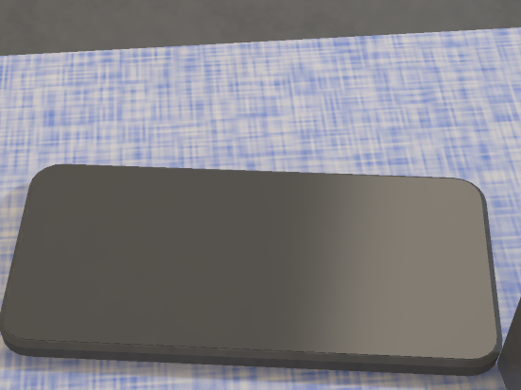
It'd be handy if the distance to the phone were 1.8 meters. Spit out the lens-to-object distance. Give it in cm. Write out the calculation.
Actual span ~ 15.3 cm
Edges: (13, 257), (495, 278)
Apparent span = sqrt((495 - 13)**2 + (278 - 257)**2) = 482 px
Focal length ~ 1060 px
Depth = focal length * actual span / apparent span = 1060 * 15.3 / 482 = 33.6 cm
